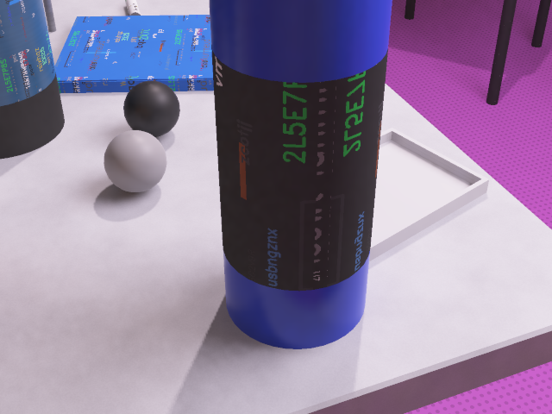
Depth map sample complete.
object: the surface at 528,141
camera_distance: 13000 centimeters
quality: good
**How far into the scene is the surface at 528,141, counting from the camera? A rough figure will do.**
It looks closer to 175 centimeters, so I'd double-check that 13000 centimeters.

